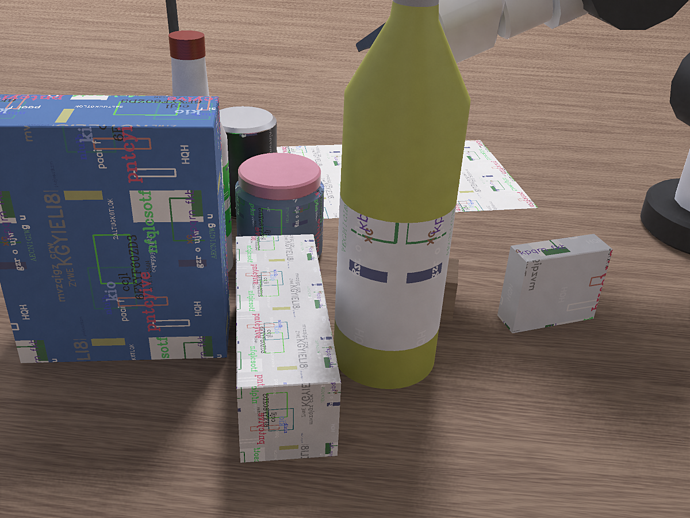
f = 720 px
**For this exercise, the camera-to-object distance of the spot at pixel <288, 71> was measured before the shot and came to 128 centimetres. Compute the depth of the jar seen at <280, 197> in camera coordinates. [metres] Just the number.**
0.677

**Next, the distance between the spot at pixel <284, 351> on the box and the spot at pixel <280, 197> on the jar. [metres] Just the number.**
0.21

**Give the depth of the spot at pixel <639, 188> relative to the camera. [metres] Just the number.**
0.928

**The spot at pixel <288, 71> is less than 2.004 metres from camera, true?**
yep

